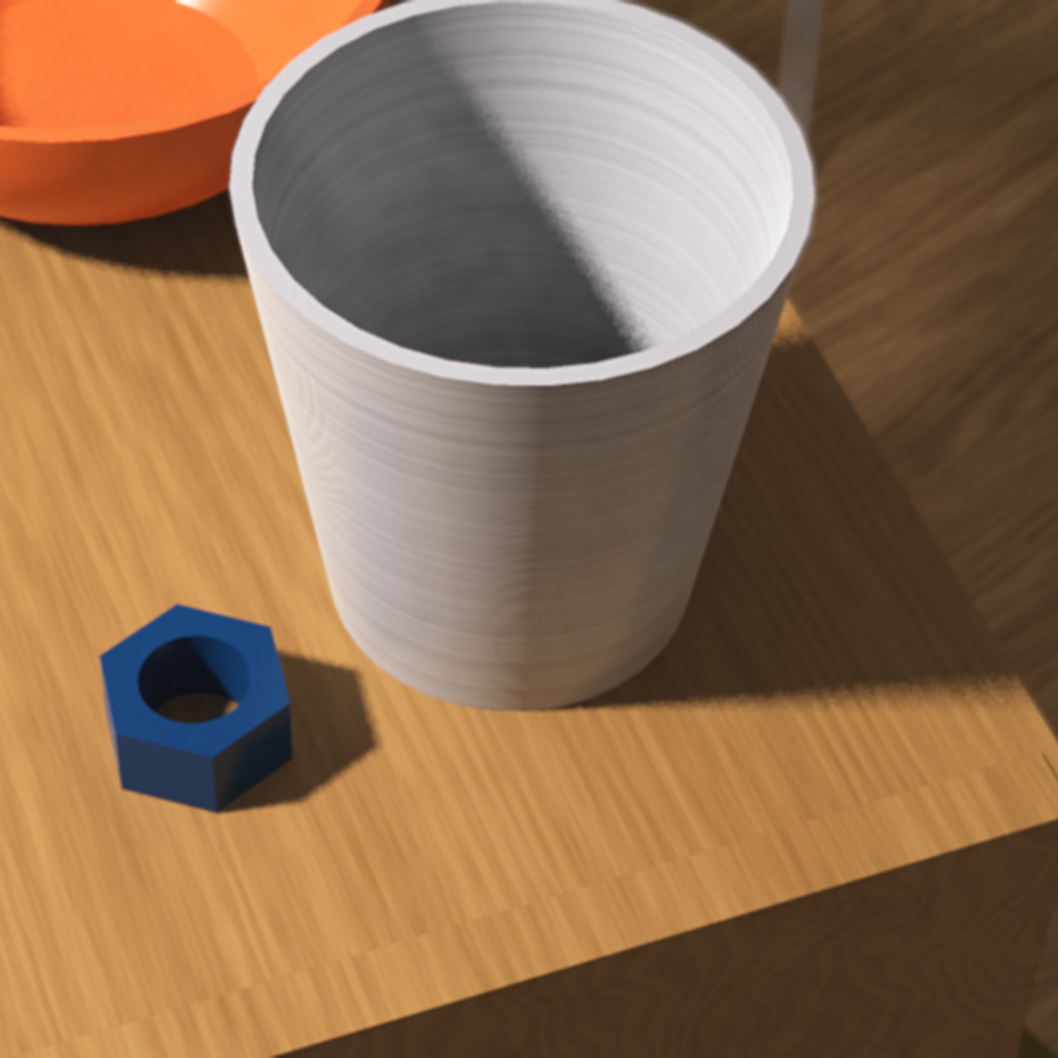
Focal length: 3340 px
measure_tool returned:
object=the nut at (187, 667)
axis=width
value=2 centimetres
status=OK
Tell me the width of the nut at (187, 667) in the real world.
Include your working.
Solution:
Actual span ≈ 2.0 cm, as given
No estimate is needed, so the answer is 2.0 cm.
